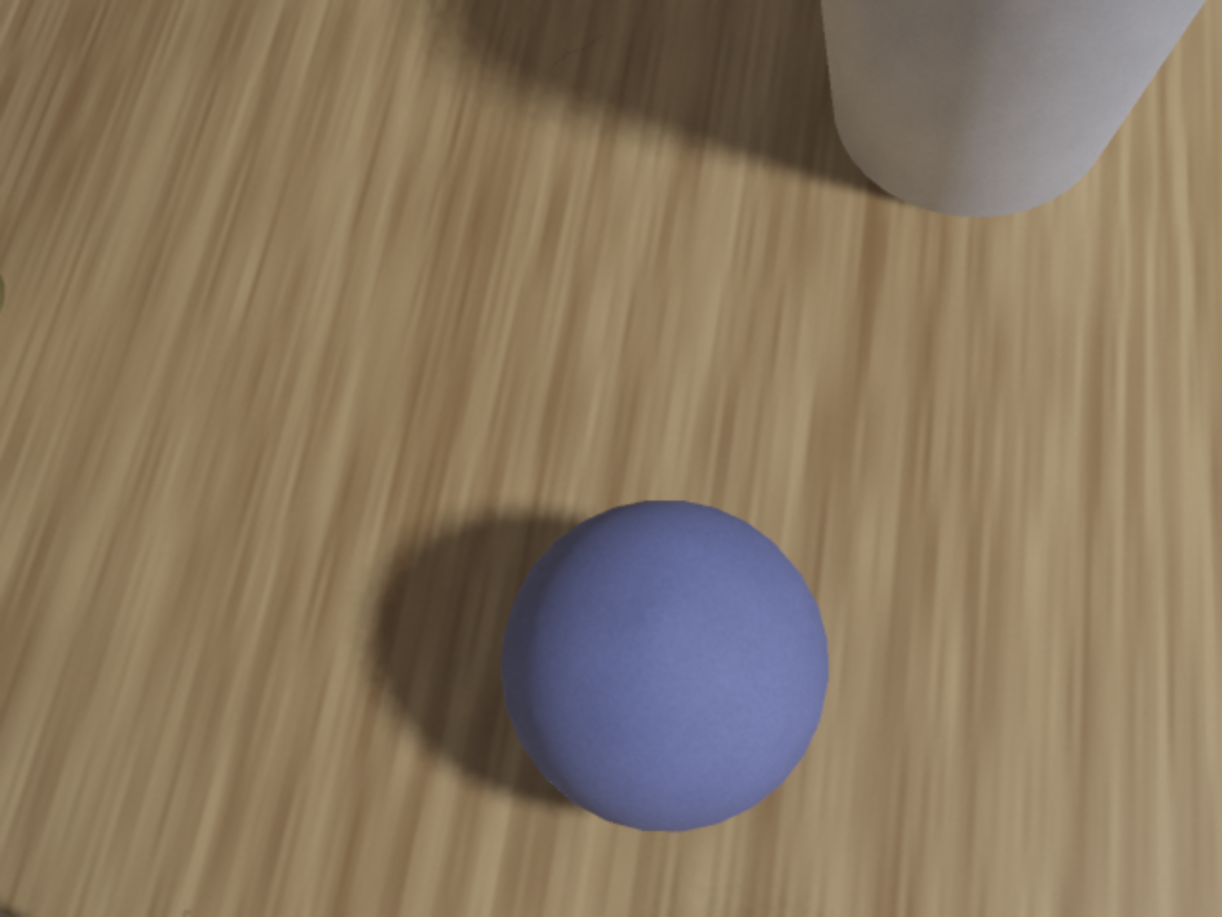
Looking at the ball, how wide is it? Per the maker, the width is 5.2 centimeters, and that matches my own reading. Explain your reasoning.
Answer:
Physical size = 5.2 cm (given)
Answer: 5.2 cm
